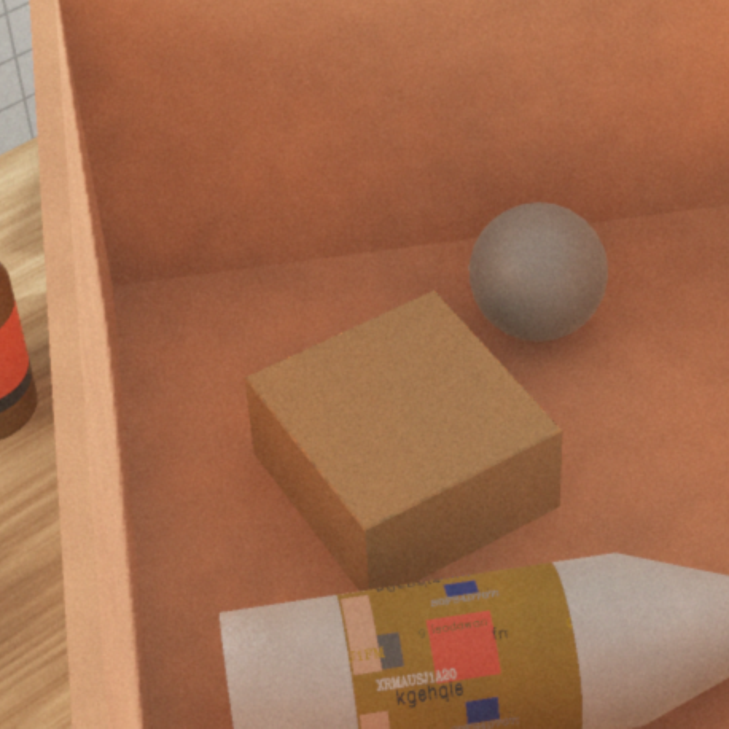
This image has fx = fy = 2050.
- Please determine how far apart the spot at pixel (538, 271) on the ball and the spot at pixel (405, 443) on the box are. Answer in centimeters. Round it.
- 10 cm.
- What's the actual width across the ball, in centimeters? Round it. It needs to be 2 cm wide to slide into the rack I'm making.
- 6 cm.
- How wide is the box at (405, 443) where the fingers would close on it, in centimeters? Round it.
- 10 cm.
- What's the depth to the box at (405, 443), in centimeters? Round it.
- 75 cm.
